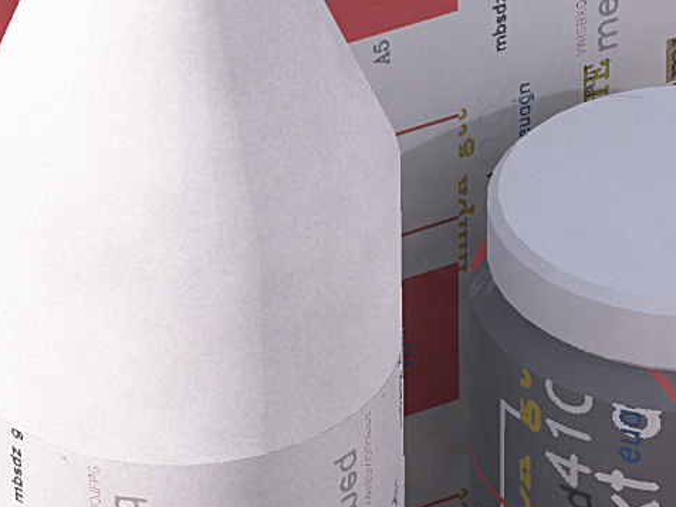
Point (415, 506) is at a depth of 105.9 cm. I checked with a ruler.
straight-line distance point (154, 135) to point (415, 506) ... 18.5 cm
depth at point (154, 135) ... 89.2 cm
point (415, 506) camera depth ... 105.9 cm
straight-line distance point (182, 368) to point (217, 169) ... 3.5 cm
